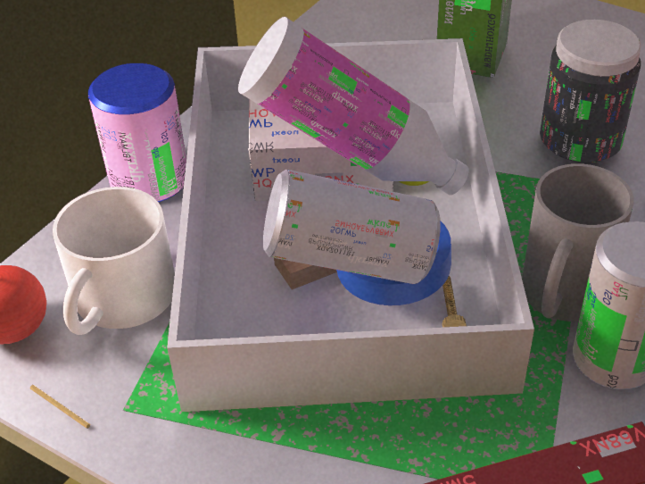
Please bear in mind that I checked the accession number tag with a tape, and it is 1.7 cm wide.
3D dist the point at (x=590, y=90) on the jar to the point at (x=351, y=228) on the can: 30.8 cm
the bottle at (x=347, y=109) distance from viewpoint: 77.2 cm
